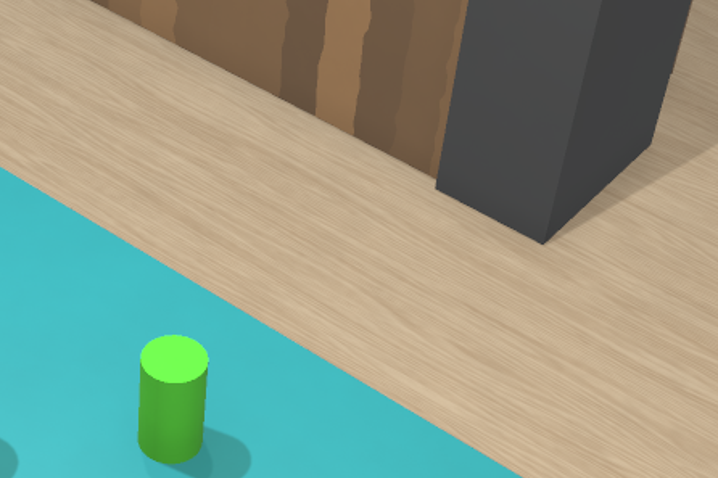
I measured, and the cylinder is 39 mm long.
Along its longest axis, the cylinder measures 39 mm.
